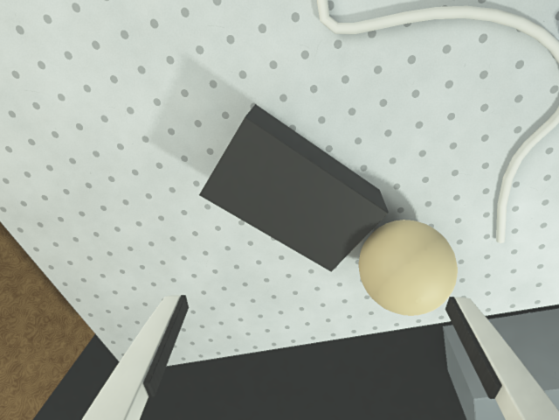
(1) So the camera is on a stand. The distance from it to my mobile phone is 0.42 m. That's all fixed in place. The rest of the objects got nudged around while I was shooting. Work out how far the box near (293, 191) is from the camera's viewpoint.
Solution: Roughly 0.227 m
